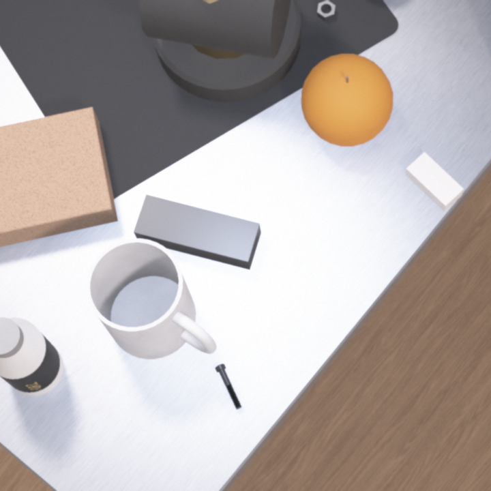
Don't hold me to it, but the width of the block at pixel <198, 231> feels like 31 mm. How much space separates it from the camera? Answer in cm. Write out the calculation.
True span ≈ 4.2 cm
Edge pixels: (191, 254), (203, 208)
Apparent span = √((203 - 191)² + (254 - 208)²) = 48 px
Focal length ≈ 1250 px
Distance = focal length · true span / apparent span = 1250 · 4.2 / 48 = 109.4 cm
